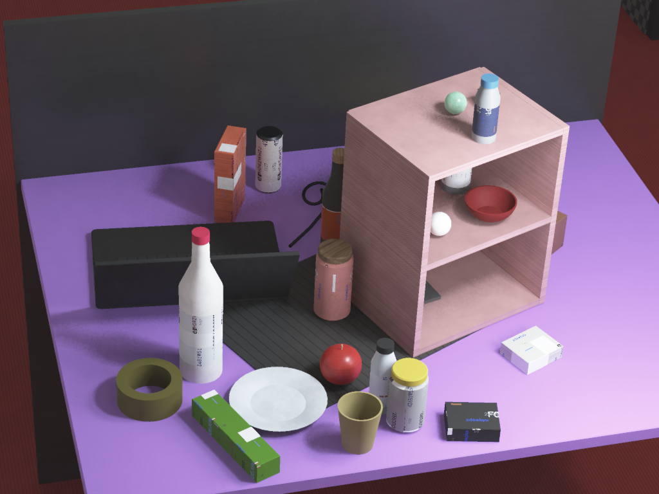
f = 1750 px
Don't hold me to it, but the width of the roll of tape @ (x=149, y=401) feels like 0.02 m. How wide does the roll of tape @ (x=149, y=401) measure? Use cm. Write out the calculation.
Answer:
Distance from the camera ≈ 299.7 cm
Endpoints: (116, 389), (182, 389)
Span in pixels = 182 - 116 = 66 px
True span = distance from the camera * span in pixels / focal length = 299.7 * 66 / 1750 = 11.3 cm
